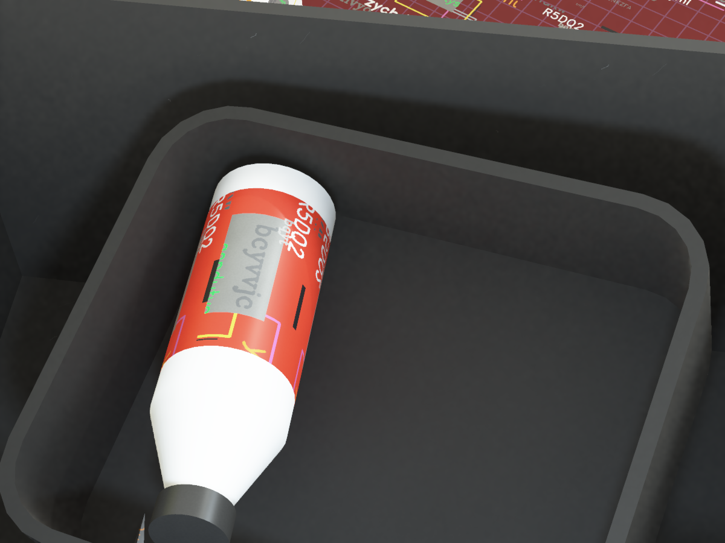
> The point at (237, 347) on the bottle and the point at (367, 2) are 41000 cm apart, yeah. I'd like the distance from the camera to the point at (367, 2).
227.4 cm
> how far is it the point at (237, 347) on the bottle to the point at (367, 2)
It looks closer to 174.3 cm, so I'd double-check that 41000 cm.
